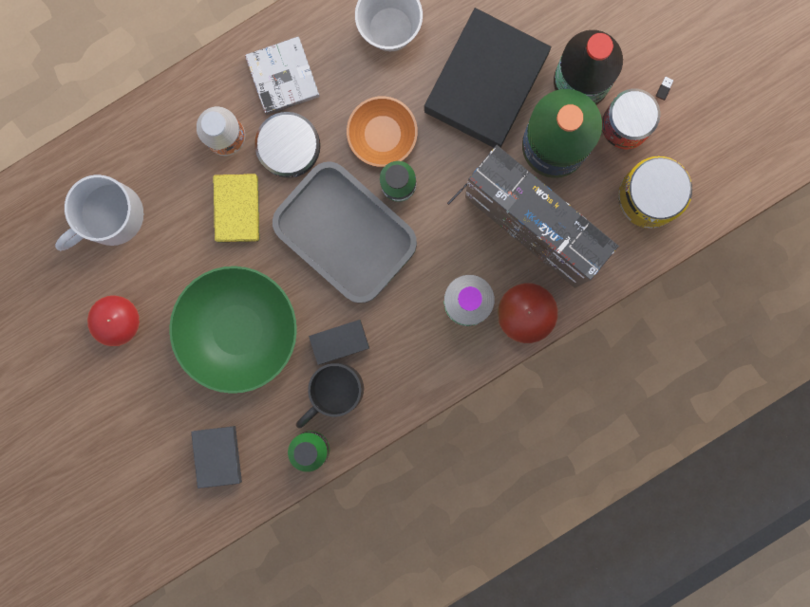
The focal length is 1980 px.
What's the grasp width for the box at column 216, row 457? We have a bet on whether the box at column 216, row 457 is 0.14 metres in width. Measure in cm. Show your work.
Depth ~ 259.2 cm
Edge pixels: (195, 459), (238, 454)
Apparent size = sqrt((238 - 195)**2 + (459 - 454)**2) = 43 px
Physical size = depth * apparent size / focal length = 259.2 * 43 / 1980 = 5.6 cm
